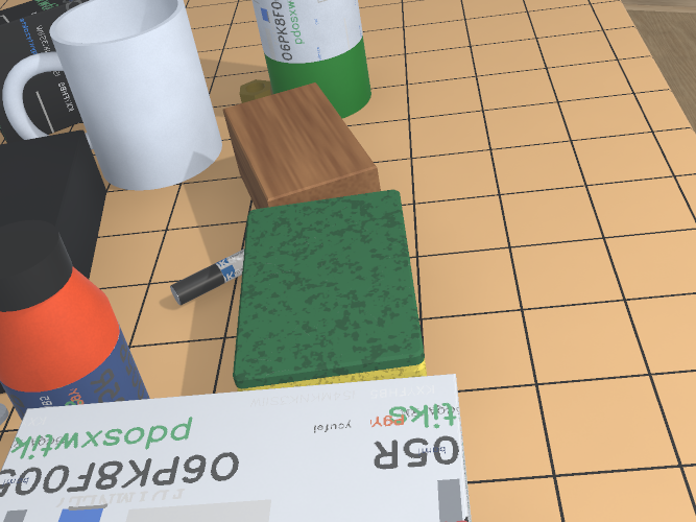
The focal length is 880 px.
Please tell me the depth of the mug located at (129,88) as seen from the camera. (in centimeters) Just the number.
45.6

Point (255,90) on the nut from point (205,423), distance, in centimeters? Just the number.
34.6

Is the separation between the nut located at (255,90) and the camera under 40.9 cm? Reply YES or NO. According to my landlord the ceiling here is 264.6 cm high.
NO

